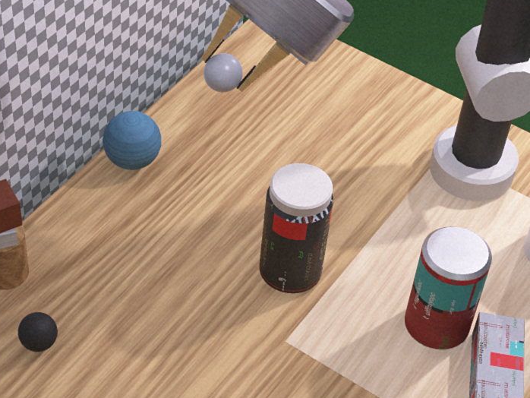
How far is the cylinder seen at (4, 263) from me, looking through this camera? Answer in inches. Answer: 50.8
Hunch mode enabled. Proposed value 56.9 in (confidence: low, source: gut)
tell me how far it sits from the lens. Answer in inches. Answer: 50.8
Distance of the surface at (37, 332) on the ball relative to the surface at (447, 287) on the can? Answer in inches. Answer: 15.7
